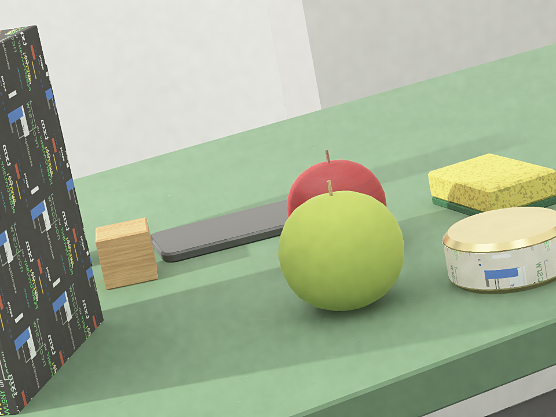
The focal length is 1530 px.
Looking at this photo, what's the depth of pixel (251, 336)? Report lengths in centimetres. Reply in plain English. Roughly 100.6 cm.
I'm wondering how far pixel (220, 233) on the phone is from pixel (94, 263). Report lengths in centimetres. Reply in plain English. Looks like 10.7 cm.
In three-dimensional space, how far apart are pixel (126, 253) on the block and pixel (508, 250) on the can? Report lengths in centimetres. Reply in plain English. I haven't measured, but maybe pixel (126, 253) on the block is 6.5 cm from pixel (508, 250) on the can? Close to 31.7 cm.
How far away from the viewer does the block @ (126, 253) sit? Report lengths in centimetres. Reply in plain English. I'd say 115.8 cm.
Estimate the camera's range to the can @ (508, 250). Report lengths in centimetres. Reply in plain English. Maybe 98.3 cm.
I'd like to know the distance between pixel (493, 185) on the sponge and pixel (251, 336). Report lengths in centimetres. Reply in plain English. It comes to 25.1 cm.
